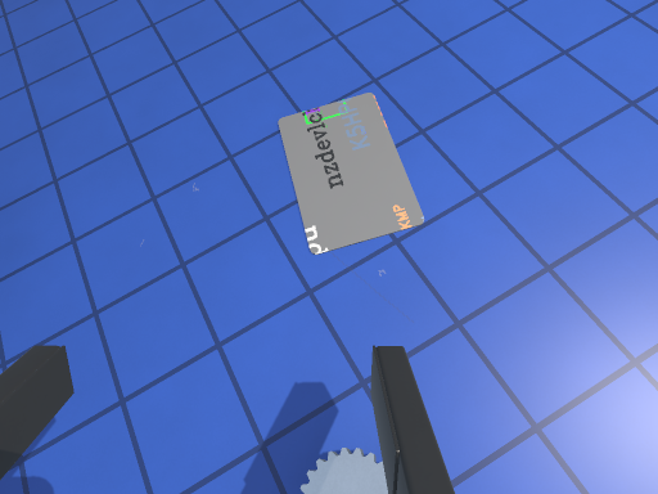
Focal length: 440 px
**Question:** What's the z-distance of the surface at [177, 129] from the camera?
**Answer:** roughly 249 millimetres

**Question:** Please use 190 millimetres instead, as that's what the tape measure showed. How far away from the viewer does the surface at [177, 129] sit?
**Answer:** 190 millimetres

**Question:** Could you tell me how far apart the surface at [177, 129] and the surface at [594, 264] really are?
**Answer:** roughly 166 millimetres

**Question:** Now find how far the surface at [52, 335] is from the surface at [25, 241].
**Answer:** roughly 45 millimetres

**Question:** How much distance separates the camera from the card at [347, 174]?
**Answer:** roughly 166 millimetres

